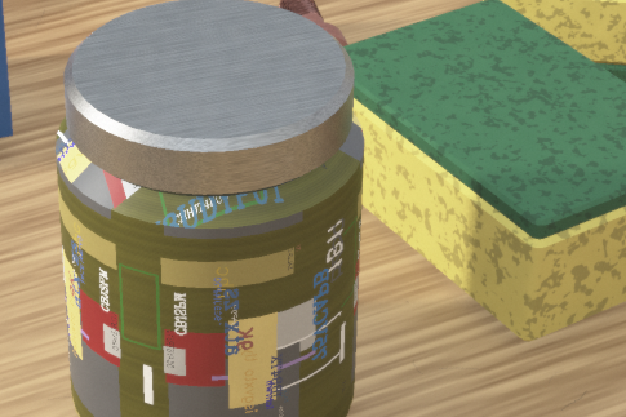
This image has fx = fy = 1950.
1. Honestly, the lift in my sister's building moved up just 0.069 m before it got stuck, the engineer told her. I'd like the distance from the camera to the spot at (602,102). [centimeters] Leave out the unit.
54.3
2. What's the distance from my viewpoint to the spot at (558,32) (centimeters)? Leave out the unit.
62
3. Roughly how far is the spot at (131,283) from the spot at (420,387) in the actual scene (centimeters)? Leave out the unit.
10
